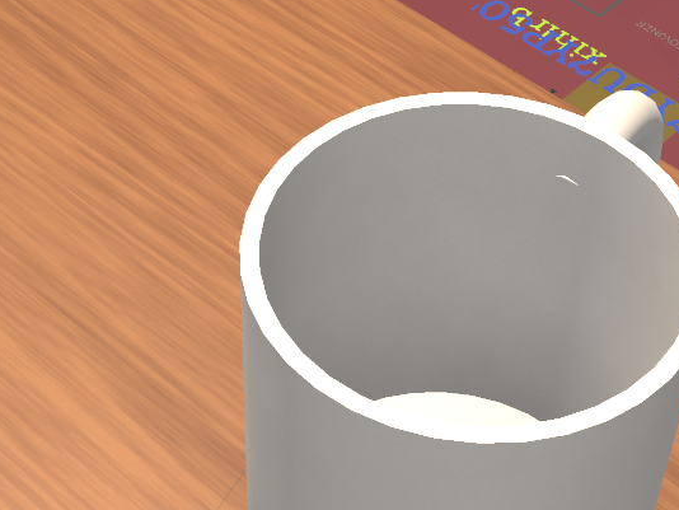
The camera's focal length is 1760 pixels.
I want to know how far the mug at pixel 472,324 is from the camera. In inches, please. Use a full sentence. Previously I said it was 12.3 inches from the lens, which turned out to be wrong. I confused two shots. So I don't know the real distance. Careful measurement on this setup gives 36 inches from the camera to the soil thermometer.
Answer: Seen from the camera, the mug at pixel 472,324 lies at a depth of 13.3 inches.
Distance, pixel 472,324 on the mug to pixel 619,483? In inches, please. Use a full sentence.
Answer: In the real scene, pixel 472,324 on the mug and pixel 619,483 are separated by 2.9 inches, point to point.
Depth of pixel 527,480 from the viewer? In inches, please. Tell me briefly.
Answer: The z-distance from the camera to pixel 527,480 is 10.1 inches.
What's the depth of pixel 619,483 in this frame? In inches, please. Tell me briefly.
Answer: In camera coordinates, pixel 619,483 has a depth of 10.6 inches.
